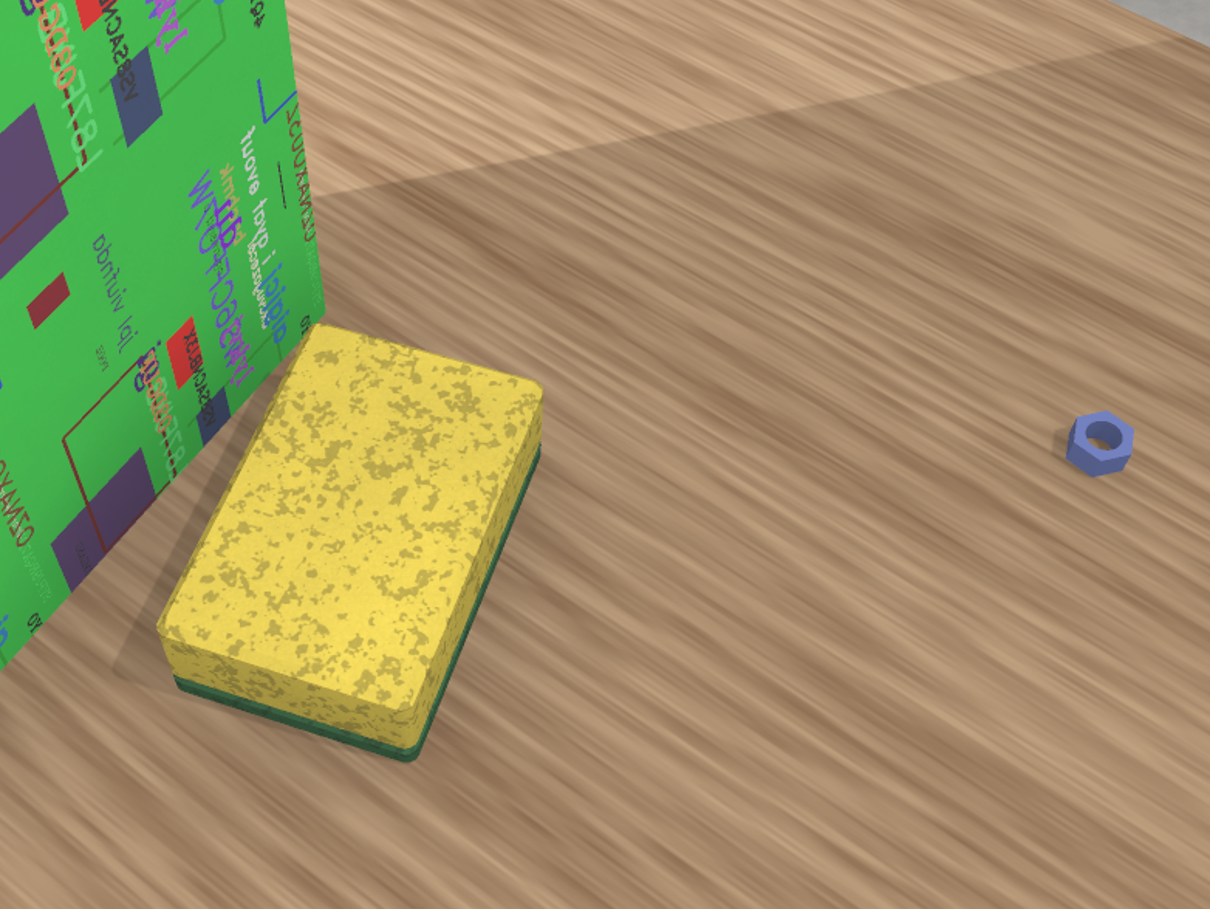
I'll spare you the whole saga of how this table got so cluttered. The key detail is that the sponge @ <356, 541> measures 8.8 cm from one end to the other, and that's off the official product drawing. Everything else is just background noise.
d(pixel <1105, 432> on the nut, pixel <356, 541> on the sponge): 17.7 cm
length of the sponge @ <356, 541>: 8.8 cm
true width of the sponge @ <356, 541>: 5.9 cm
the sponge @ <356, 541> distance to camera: 35 cm
